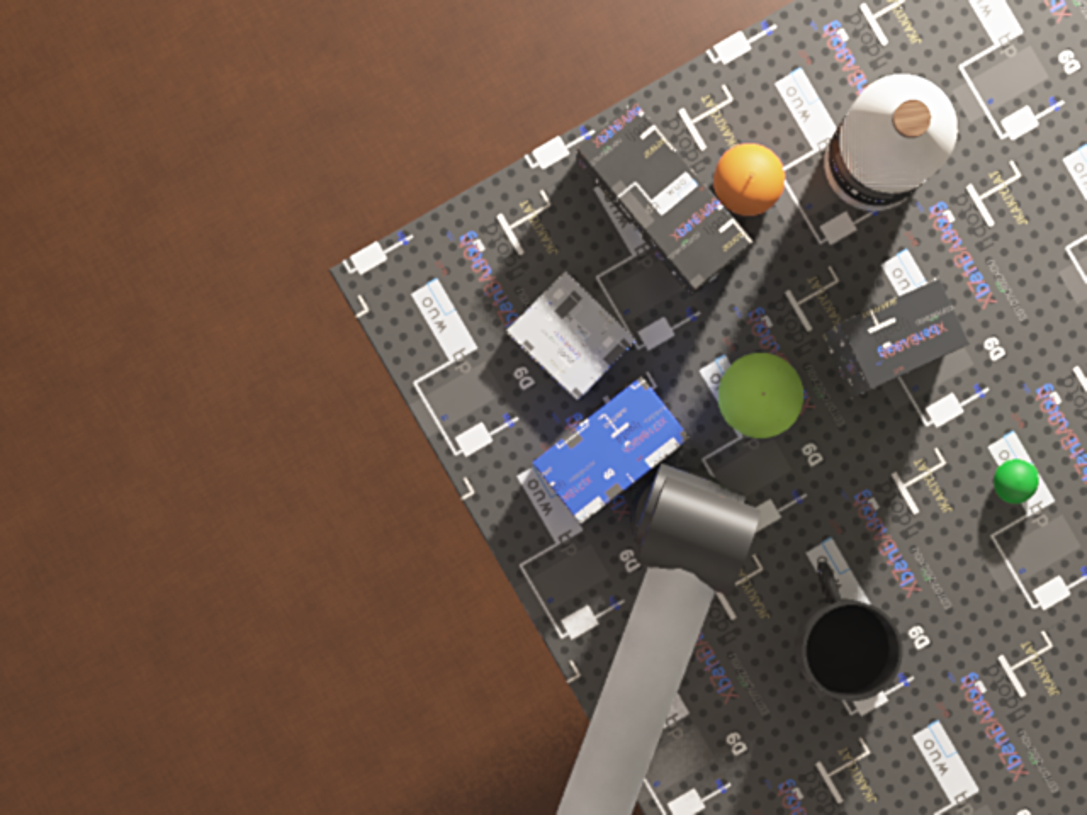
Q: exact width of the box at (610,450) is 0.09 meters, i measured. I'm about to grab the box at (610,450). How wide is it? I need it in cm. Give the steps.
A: Physical size = 9.0 cm (from the question)
No estimate is needed, so the answer is 9.0 cm.
